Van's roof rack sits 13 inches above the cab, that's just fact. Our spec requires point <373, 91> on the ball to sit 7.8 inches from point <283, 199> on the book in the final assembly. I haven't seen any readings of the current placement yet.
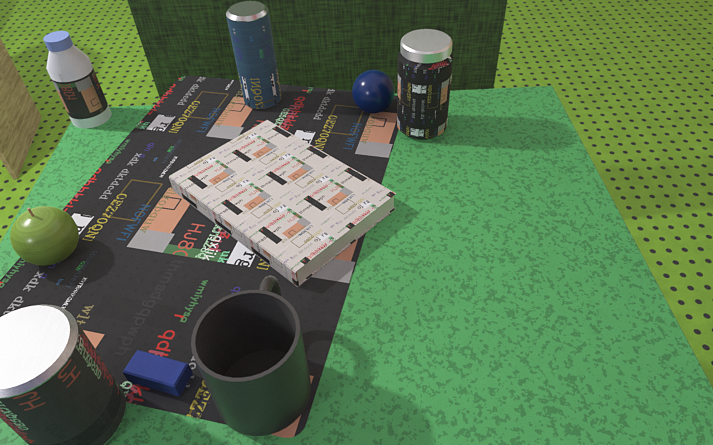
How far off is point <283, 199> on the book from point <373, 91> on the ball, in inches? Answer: 8.1
